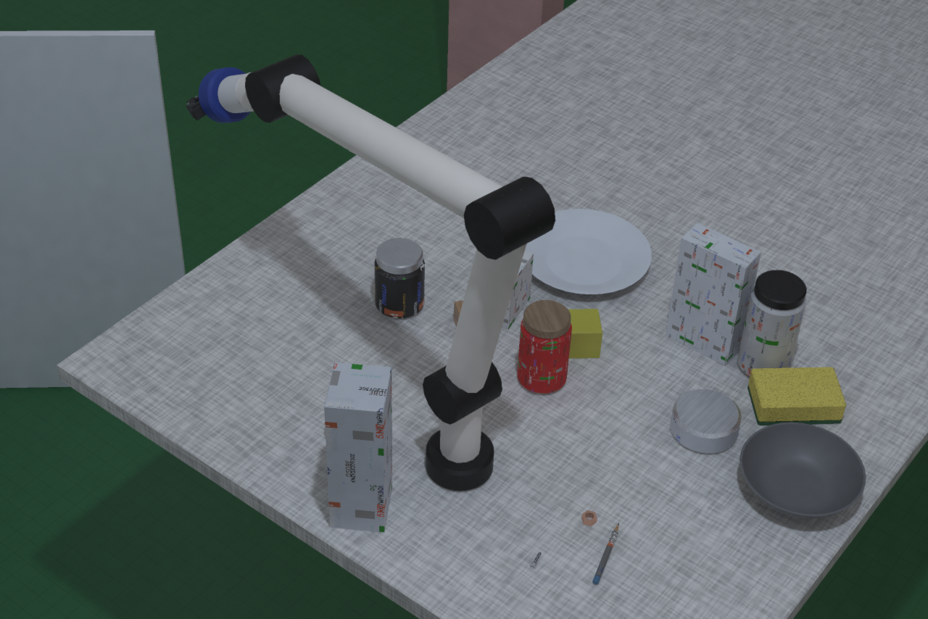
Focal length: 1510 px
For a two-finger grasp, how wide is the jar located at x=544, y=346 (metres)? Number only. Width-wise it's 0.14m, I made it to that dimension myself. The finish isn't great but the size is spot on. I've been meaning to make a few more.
0.14
